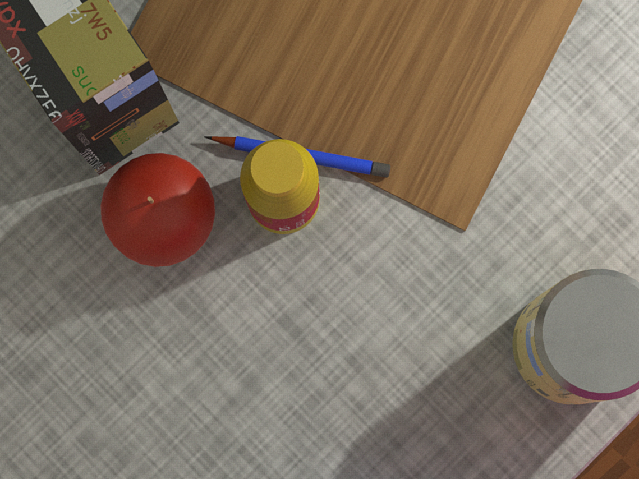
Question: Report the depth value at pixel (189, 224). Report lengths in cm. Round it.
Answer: 88 cm.

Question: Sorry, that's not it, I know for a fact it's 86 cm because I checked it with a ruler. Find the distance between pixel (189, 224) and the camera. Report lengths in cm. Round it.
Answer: 86 cm.

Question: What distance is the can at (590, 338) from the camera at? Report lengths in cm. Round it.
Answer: 80 cm.

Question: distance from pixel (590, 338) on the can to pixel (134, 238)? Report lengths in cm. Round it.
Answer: 27 cm.

